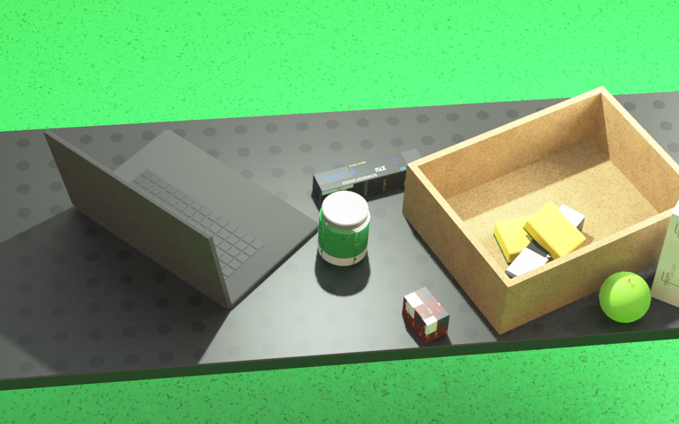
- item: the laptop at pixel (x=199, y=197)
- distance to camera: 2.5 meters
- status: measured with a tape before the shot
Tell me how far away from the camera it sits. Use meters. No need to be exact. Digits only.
2.5
